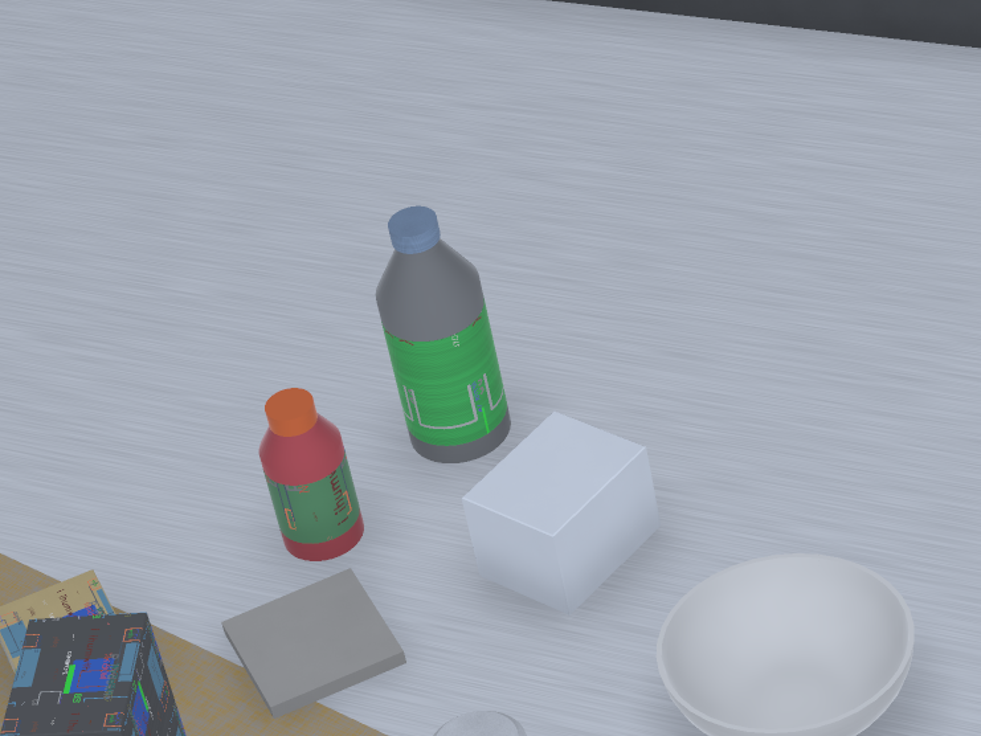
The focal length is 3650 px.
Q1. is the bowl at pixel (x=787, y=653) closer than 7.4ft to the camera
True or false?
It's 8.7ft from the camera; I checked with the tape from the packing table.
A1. False

